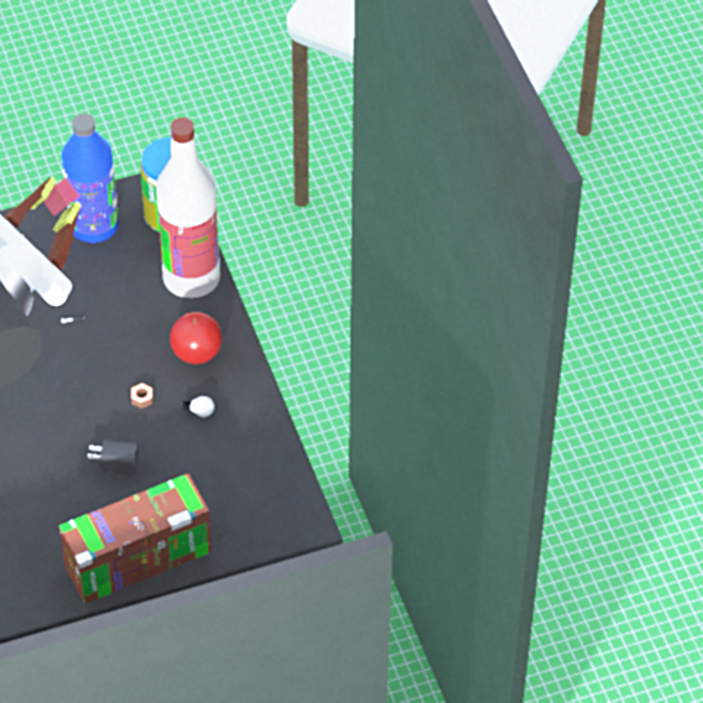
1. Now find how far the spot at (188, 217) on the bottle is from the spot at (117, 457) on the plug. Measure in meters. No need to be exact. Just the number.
0.3
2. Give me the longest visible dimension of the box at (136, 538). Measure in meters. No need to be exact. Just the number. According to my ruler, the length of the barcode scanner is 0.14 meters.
0.2
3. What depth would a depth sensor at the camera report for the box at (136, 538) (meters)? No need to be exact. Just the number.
3.3
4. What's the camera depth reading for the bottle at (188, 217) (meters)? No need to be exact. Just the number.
3.5
